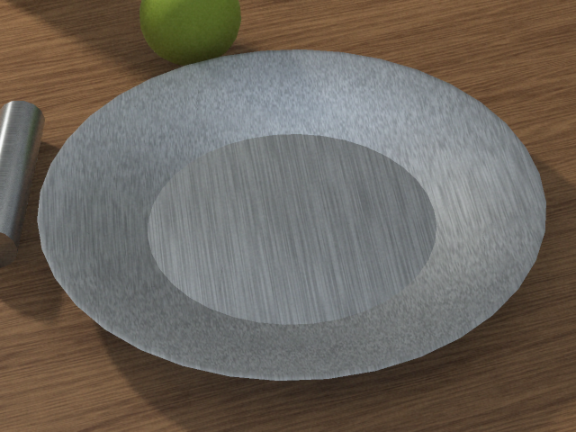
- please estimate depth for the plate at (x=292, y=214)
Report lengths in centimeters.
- 93 cm
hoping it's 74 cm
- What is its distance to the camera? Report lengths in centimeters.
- 93 cm
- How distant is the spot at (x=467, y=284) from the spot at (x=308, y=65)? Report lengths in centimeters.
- 20 cm
